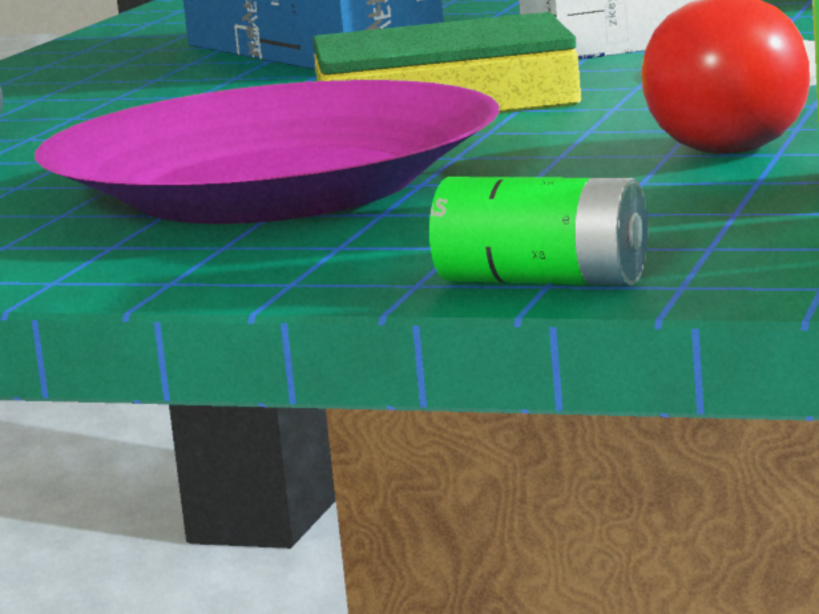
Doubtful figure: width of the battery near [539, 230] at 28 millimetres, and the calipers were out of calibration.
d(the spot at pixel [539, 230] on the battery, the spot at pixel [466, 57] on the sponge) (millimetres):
276
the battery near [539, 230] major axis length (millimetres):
67
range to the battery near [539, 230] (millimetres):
651
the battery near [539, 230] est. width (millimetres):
32
